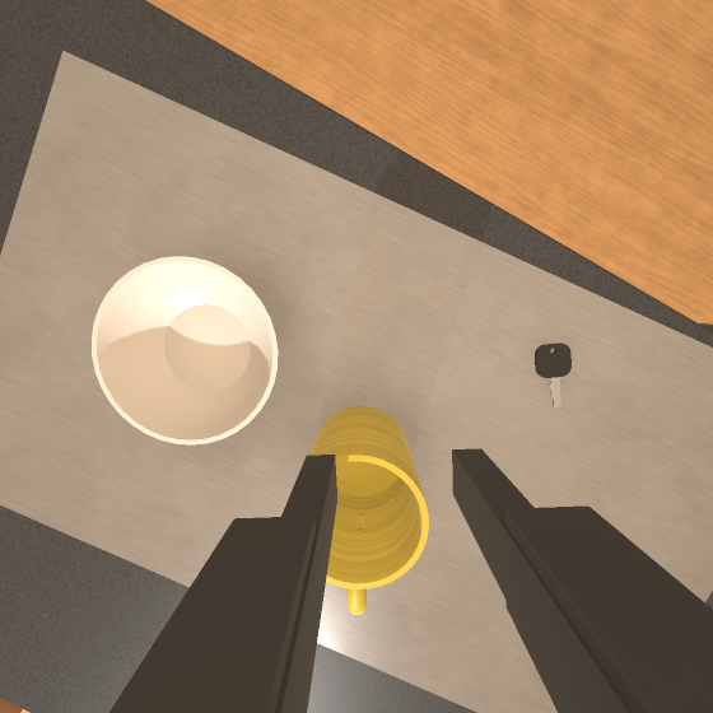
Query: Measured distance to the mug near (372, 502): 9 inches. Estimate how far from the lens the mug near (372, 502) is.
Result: 9 inches from the camera.
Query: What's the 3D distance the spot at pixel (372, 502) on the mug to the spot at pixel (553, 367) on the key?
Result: 6 inches
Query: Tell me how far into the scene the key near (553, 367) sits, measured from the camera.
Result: 9 inches.
